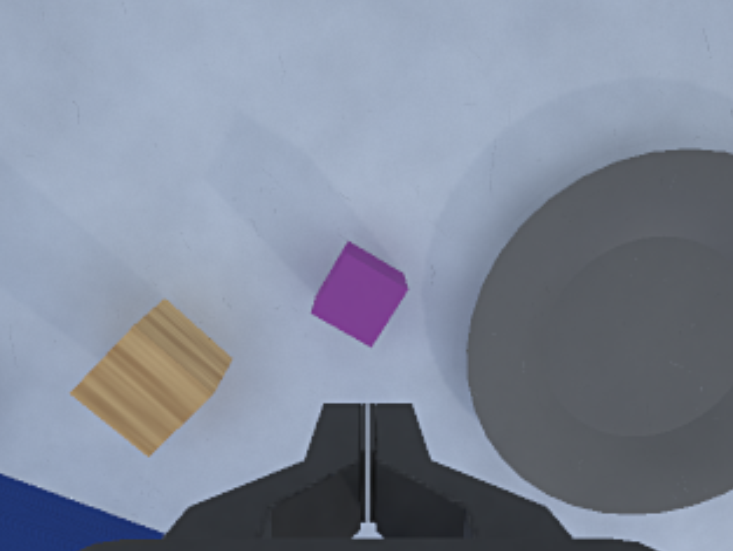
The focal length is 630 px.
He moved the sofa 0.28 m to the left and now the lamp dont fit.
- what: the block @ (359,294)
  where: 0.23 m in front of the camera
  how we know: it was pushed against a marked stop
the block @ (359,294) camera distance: 0.23 m
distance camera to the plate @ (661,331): 0.26 m
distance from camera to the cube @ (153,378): 0.23 m
